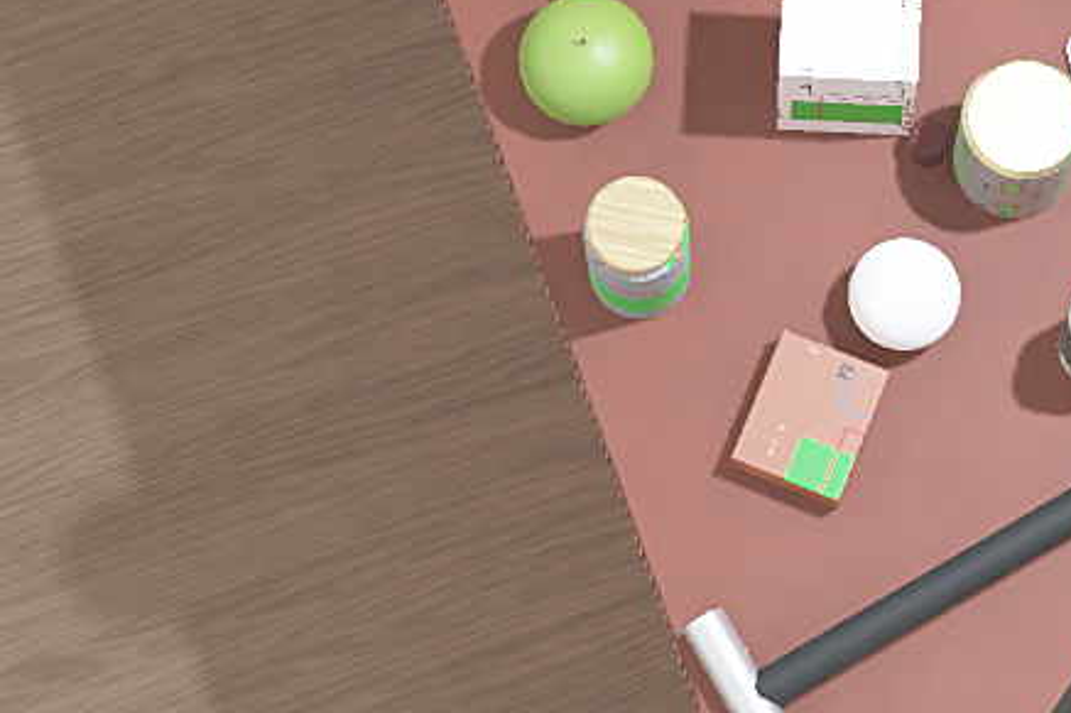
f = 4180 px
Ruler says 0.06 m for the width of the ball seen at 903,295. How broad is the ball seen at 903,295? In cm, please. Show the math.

True span ≈ 6.0 cm (from the question)
Answer: 6.0 cm
